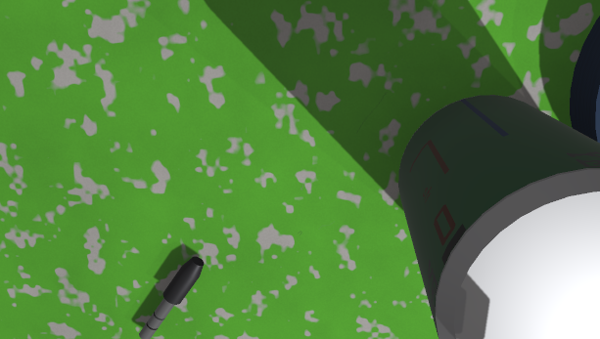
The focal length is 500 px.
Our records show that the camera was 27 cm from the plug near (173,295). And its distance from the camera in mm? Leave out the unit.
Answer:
270
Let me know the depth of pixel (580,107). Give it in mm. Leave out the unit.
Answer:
218
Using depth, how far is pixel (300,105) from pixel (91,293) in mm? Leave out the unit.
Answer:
162
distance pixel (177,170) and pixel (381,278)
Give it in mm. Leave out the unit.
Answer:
123
